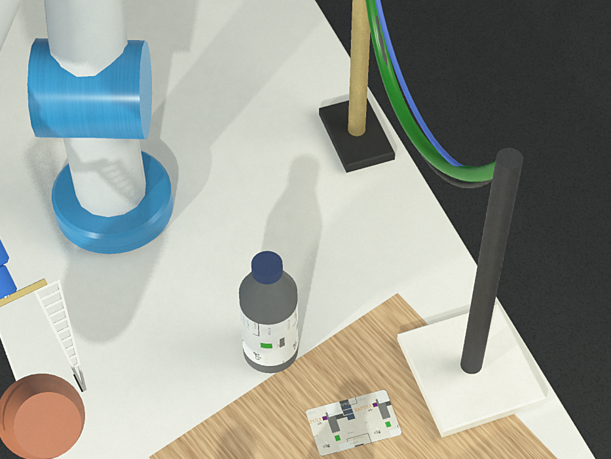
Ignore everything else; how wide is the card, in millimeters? 51 mm
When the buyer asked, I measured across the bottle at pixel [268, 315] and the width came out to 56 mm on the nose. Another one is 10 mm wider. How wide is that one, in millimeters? 66 mm
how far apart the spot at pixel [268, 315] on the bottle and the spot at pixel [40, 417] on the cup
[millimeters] 297 mm
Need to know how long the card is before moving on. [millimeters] 85 mm
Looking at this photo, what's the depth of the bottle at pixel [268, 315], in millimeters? 1338 mm
